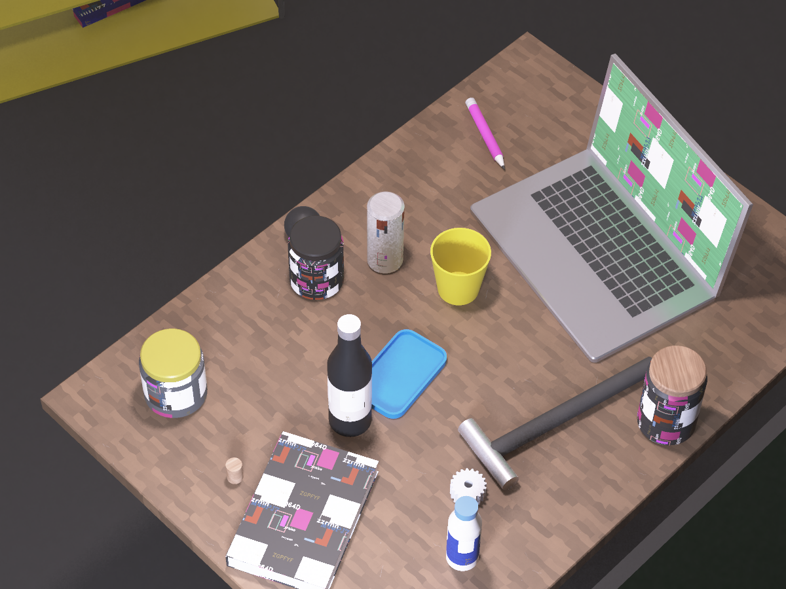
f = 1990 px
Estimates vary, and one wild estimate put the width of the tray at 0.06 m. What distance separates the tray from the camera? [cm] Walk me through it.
Actual size ≈ 8.6 cm
Edge pixels: (378, 354), (422, 391)
Apparent size = √((422 - 378)² + (391 - 354)²) = 57 px
Distance from the camera = focal length × actual size / apparent size = 1990 × 8.6 / 57 = 300.2 cm
